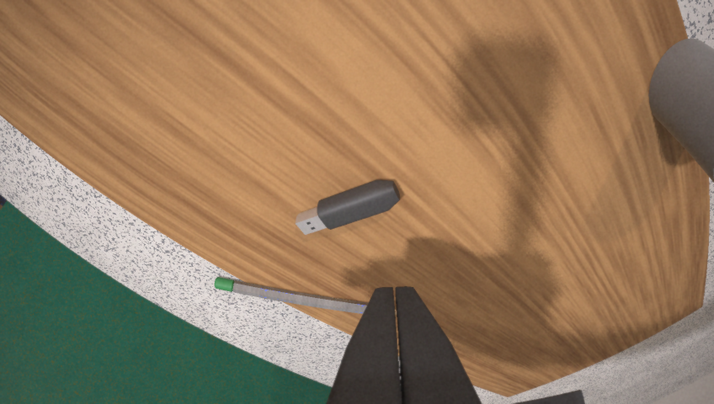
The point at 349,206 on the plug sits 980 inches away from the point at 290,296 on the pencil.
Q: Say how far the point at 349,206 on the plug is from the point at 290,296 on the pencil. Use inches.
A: Roughly 3.3 inches. The 980 inches figure must have the wrong number or unit.
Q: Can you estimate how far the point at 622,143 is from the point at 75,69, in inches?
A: About 9.2 inches, straight-line.
